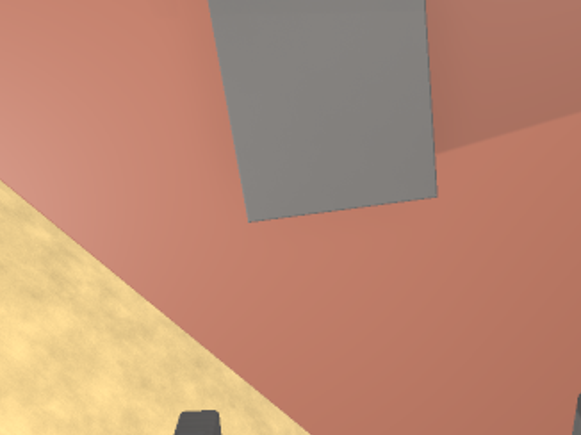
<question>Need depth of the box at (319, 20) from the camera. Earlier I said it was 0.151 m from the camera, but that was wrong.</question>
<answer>I'd say 0.185 m.</answer>
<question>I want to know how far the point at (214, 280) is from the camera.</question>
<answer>0.299 m or so.</answer>
